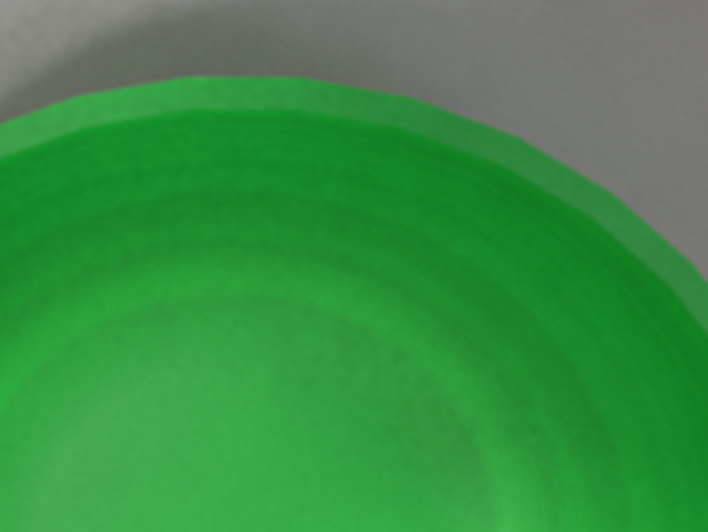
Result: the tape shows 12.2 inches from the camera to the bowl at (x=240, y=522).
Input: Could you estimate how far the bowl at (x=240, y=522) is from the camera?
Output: 12.2 inches.
